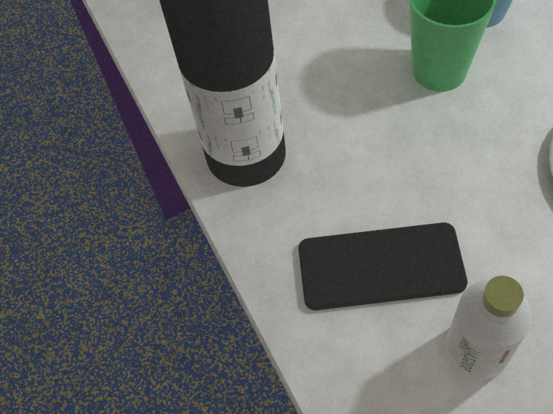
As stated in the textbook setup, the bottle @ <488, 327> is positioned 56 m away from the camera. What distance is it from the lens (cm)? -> About 56.3 centimetres, going by the photo. Is 56 m a typo?
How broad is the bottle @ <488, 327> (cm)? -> 5.7 centimetres
